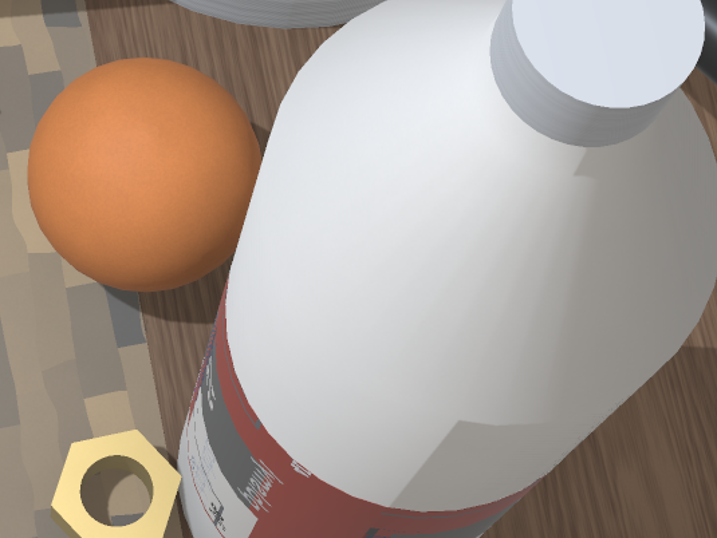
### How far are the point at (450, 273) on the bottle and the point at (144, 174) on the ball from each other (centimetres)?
I get 22 centimeters.

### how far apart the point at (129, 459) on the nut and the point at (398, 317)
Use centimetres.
roughly 23.7 centimeters

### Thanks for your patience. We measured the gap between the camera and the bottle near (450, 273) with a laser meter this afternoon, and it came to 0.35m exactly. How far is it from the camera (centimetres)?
Depth: 35 centimeters.

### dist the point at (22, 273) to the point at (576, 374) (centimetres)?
It comes to 28.1 centimeters.

